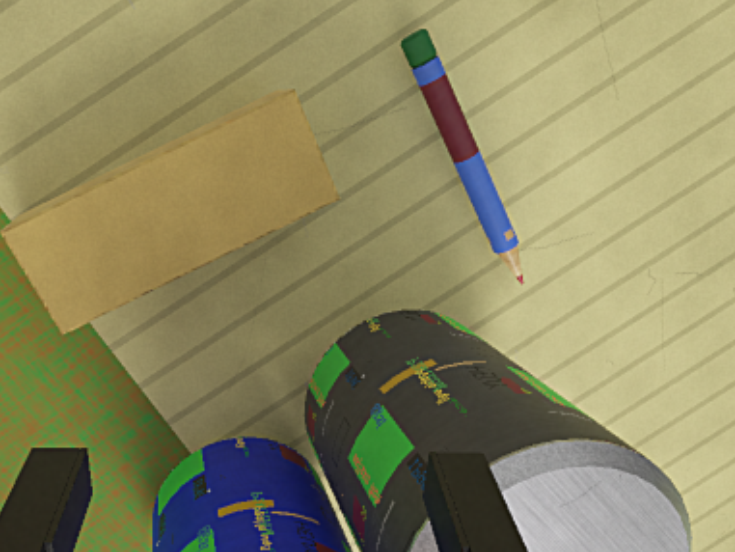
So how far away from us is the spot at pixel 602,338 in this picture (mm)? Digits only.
284
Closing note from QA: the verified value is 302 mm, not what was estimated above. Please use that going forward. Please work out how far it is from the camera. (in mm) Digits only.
302
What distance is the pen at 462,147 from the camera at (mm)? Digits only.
253
